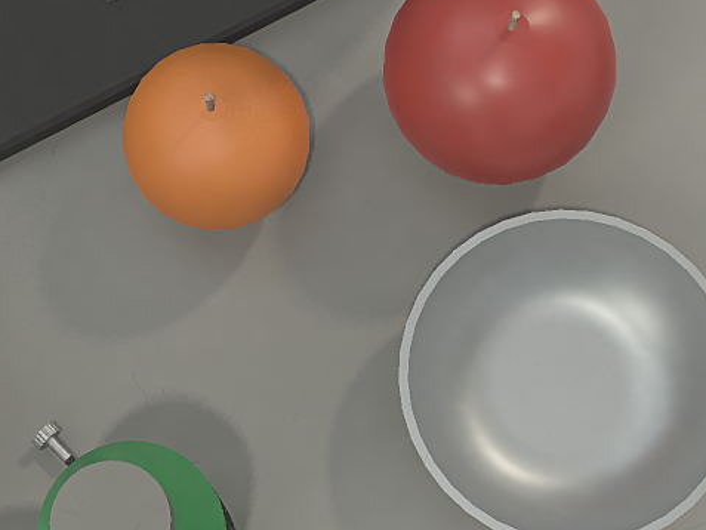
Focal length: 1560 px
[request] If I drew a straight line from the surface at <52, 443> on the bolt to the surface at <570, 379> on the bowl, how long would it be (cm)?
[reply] Roughly 17.8 centimeters in a straight line.
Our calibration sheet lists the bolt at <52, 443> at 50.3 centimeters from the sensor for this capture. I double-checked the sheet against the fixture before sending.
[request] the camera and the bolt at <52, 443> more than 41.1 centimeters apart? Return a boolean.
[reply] true
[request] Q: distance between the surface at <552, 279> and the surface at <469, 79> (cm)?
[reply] 8.2 centimeters
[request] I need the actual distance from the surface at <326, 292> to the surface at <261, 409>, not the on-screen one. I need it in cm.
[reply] I get 4.5 centimeters.
